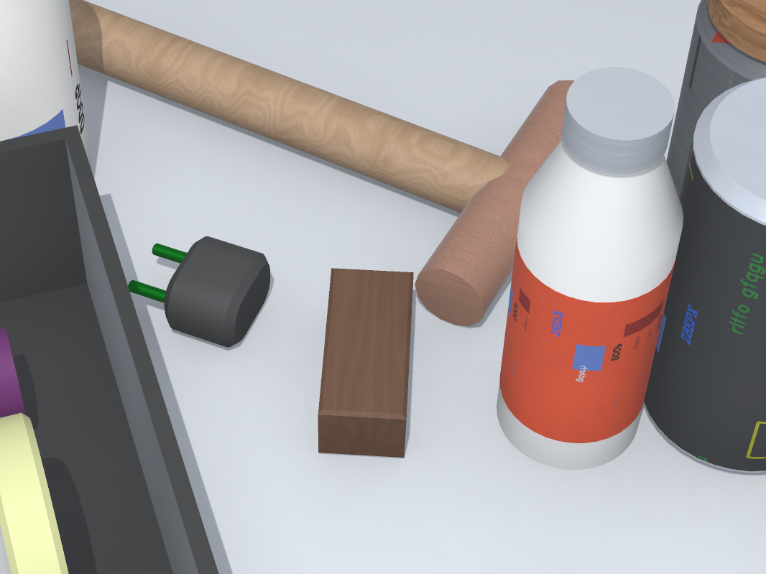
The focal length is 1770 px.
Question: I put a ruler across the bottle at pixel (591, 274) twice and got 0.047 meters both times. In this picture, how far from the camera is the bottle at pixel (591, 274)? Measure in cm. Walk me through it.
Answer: True size ≈ 4.7 cm (from the question)
Edge pixels: (515, 257), (670, 279)
Apparent size = √((670 − 515)² + (279 − 257)²) = 157 px
Depth = focal length × true size / apparent size = 1770 × 4.7 / 157 = 53.0 cm
